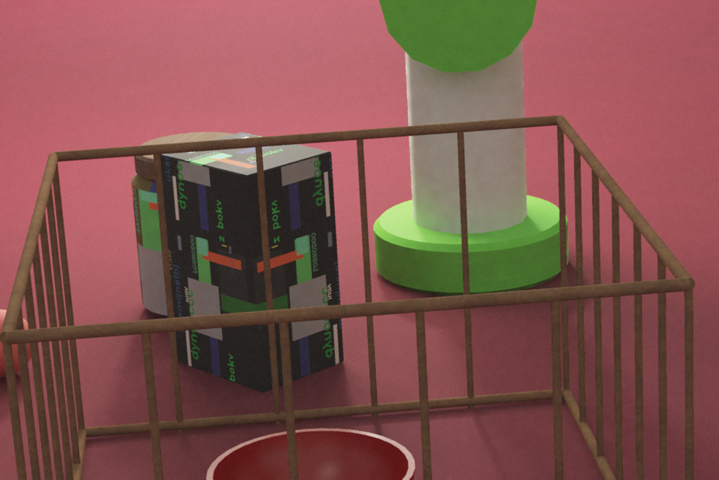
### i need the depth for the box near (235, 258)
1092 millimetres

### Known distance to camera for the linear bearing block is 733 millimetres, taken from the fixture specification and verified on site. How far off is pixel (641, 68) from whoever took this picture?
1848 millimetres

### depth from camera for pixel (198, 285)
1124 millimetres

